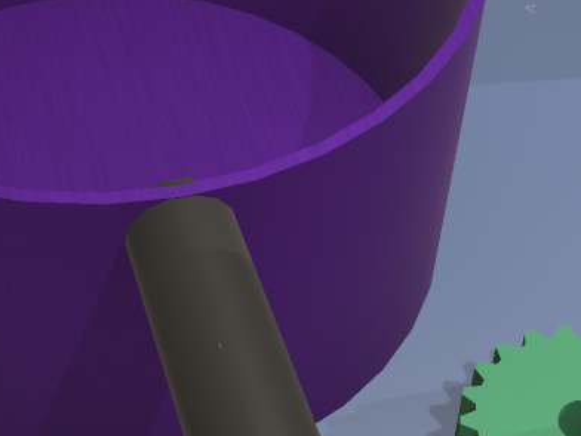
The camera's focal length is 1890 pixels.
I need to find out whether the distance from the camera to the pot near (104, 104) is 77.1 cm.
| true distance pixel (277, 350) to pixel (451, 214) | 16.6 cm |
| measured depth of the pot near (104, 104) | 49.8 cm |
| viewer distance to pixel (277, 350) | 32.3 cm |
